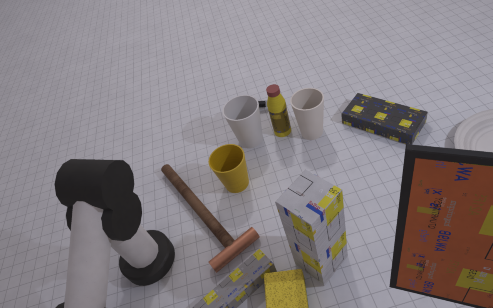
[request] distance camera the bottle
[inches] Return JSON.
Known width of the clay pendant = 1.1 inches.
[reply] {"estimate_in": 34.1}
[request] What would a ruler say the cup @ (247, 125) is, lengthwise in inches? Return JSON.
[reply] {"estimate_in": 5}
